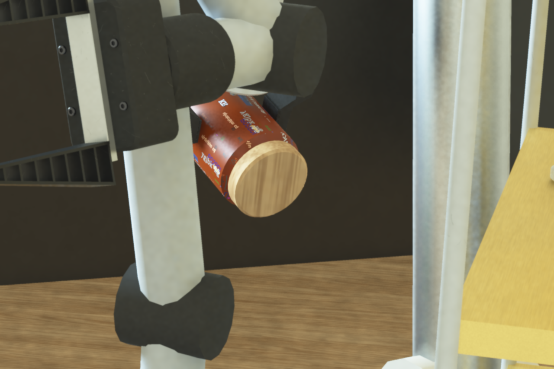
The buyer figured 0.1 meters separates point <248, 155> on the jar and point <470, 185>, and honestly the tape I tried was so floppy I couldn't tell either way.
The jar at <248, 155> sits 1.378 meters from the camera.
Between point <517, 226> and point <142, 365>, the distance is 0.37 meters.
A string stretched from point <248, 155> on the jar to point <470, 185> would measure 0.627 meters.
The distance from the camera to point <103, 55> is 0.997 meters.
